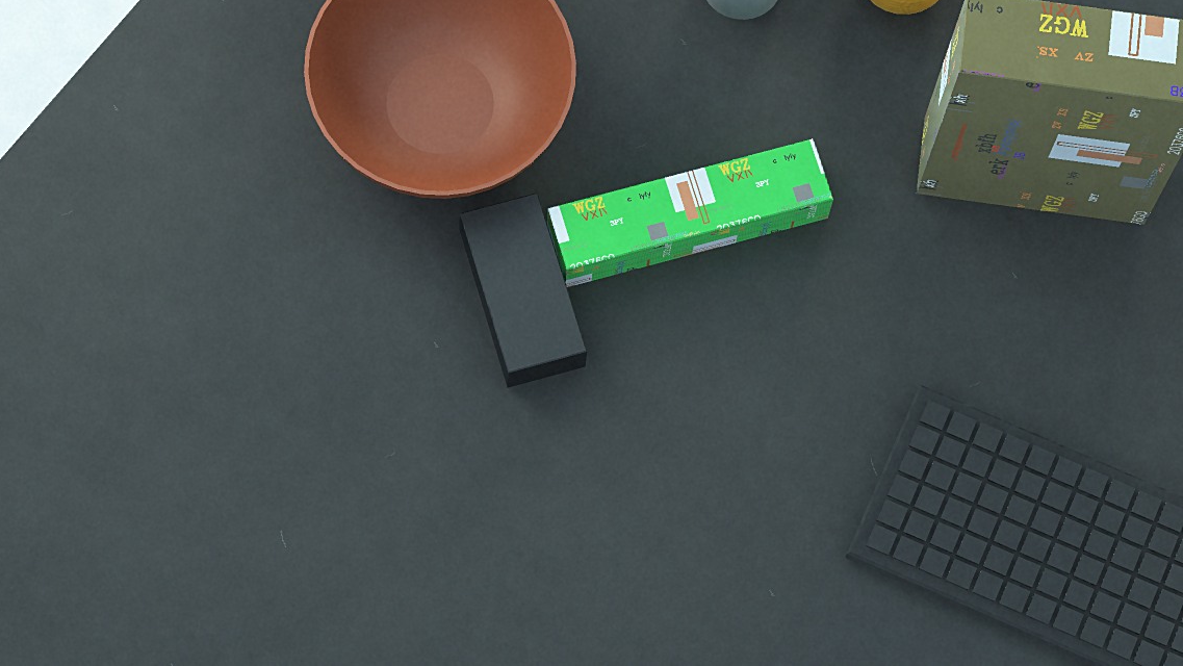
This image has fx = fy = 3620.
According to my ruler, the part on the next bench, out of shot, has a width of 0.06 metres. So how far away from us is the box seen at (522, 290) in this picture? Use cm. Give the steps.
Physical size ≈ 5.7 cm
Opposite edges: (482, 302), (563, 277)
Size in the image = √((563 − 482)² + (302 − 277)²) = 85 px
Depth = focal length × physical size / size in the image = 3620 × 5.7 / 85 = 242.8 cm
